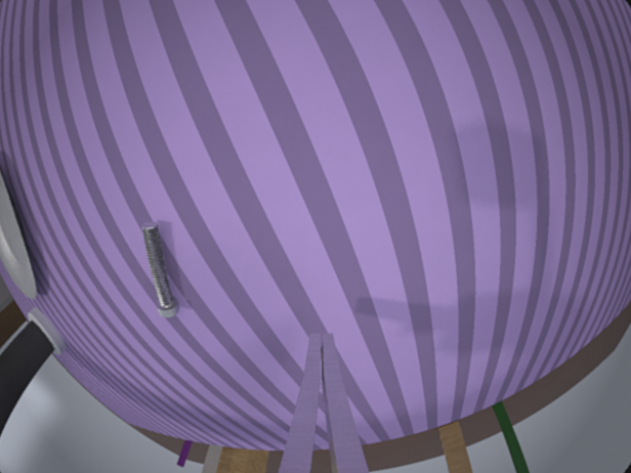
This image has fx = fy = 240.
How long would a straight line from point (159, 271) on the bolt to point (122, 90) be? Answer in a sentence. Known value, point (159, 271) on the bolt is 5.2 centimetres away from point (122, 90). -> Going straight from point (159, 271) on the bolt to point (122, 90) covers 5.2 centimetres.
